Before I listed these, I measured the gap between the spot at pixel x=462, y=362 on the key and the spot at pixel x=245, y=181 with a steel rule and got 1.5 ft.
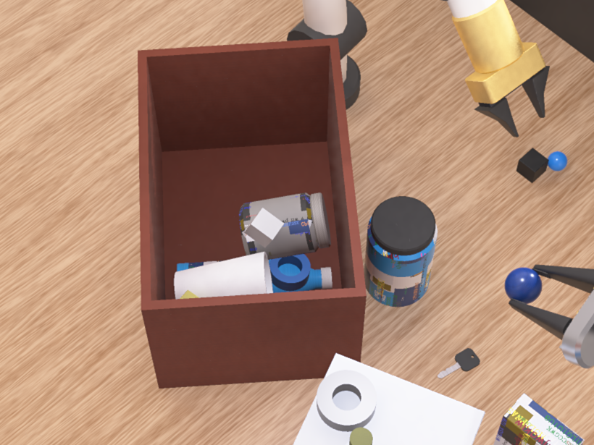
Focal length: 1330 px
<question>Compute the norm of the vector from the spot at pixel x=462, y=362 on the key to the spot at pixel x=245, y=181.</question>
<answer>1.5 ft</answer>
